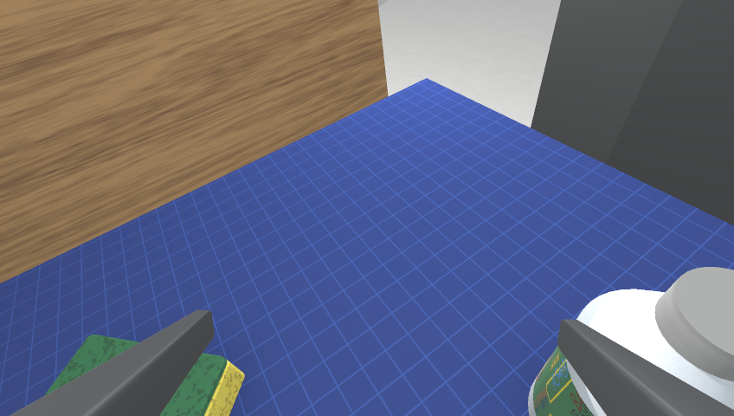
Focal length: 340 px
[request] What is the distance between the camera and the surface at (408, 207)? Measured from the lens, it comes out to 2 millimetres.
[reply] It looks closer to 326 millimetres, so I'd double-check that 2 millimetres.
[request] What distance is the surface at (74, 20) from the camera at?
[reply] 353 millimetres
